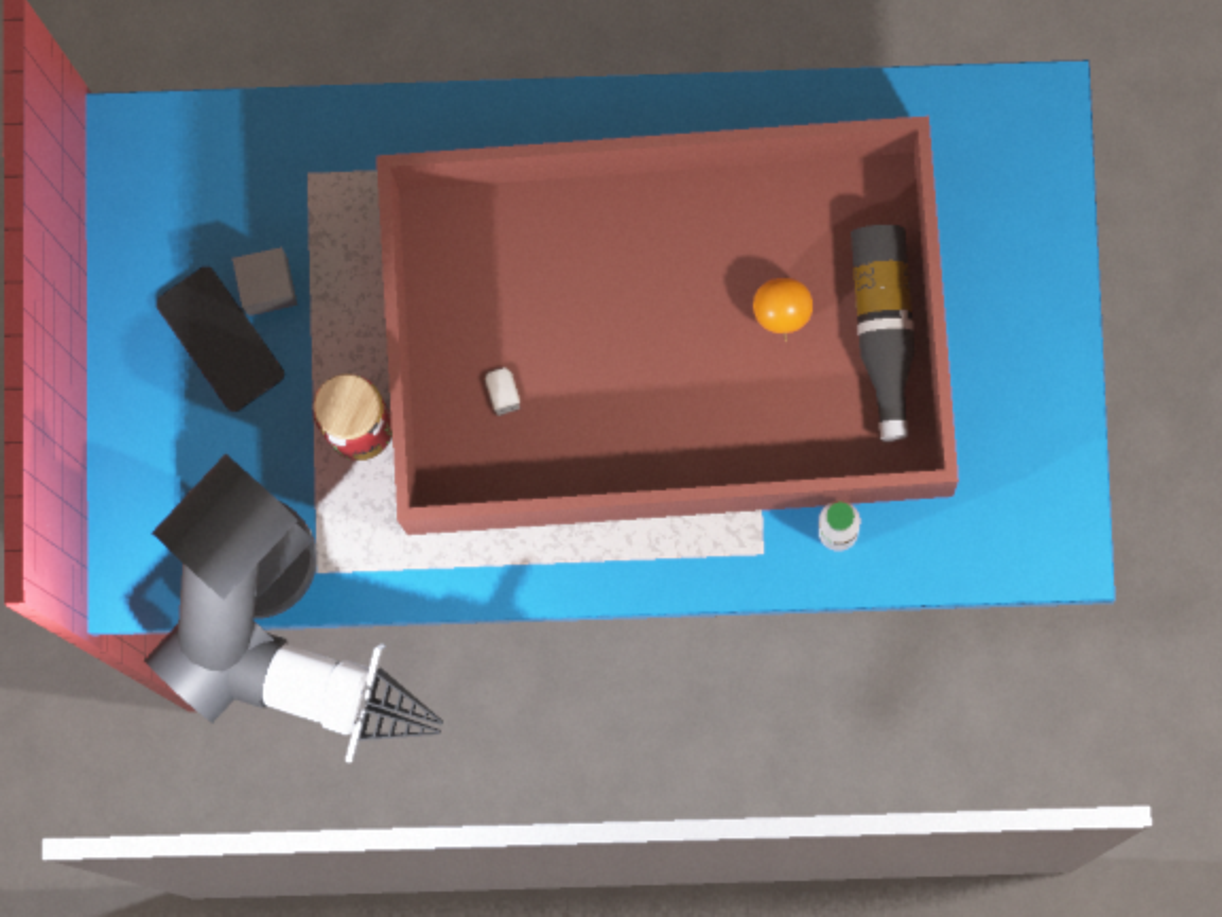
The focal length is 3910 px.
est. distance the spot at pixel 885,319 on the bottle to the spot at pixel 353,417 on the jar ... 1.9 feet
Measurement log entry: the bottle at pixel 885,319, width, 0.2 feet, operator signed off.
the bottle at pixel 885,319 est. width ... 0.2 feet
